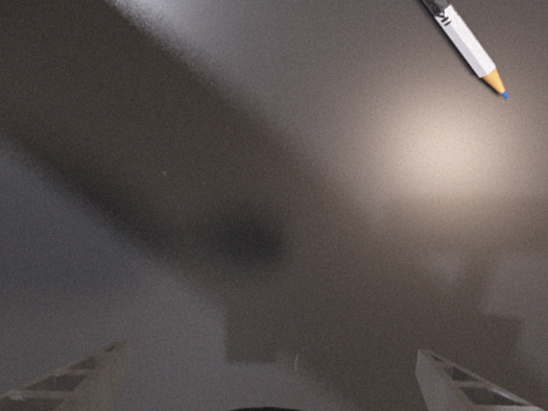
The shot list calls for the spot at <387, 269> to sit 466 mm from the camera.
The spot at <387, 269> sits 229 mm from the camera.
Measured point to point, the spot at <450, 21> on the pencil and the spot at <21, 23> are 193 mm apart.
